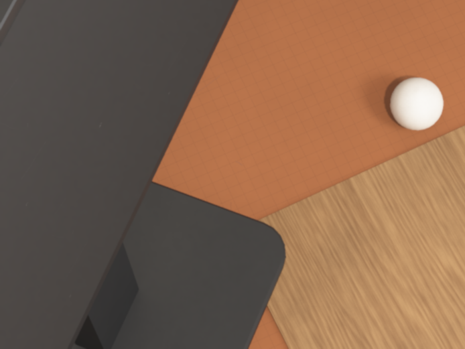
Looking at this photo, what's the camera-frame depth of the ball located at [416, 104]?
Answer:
1178mm
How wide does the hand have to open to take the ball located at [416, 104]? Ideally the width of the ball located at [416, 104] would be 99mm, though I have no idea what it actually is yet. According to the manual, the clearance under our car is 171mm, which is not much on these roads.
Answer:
39mm
